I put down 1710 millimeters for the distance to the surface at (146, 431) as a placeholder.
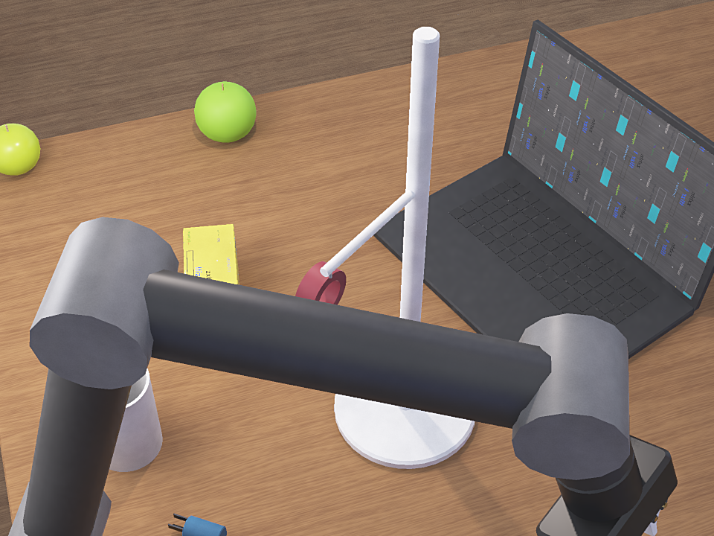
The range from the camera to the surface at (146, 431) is 1237 millimeters.
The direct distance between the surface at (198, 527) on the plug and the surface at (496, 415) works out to 487 millimeters.
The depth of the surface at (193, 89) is 3028 millimeters.
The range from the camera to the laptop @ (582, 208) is 1502 millimeters.
